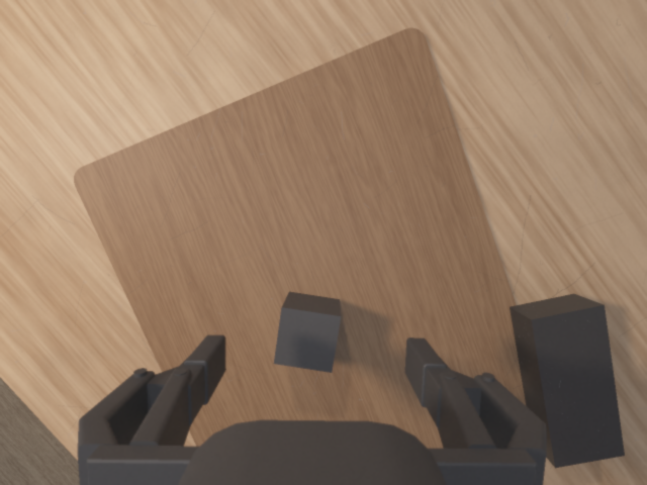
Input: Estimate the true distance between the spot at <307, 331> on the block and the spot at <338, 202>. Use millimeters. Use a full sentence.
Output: Measured in 3D, the distance from the spot at <307, 331> on the block to the spot at <338, 202> is 90 millimetres.
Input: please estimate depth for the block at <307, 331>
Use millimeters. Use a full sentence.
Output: The block at <307, 331> is at a depth of 206 millimetres.
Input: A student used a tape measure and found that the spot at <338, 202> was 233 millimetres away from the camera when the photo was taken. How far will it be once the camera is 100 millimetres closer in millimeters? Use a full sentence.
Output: That would be 133 millimetres.
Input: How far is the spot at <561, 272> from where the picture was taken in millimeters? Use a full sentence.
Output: The range from the camera to the spot at <561, 272> is 237 millimetres.
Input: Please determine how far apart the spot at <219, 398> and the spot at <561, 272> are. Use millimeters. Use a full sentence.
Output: The direct distance between the spot at <219, 398> and the spot at <561, 272> works out to 267 millimetres.
